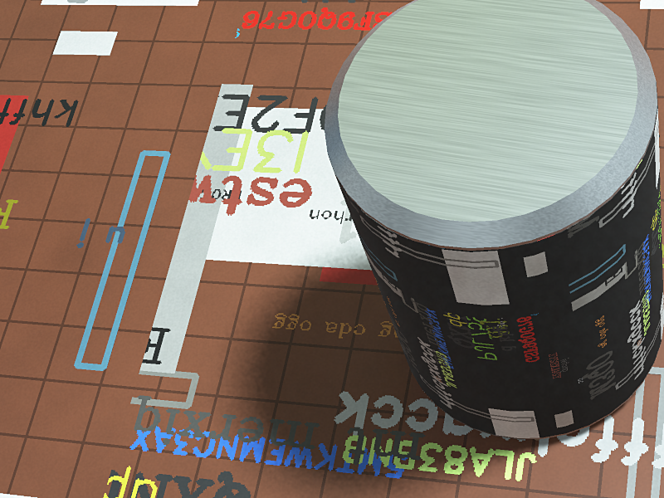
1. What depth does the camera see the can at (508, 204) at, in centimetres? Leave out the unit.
28.4
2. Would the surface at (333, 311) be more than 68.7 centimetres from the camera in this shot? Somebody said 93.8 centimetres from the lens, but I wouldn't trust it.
No.
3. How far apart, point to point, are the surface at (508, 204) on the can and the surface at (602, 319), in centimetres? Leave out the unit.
5.5
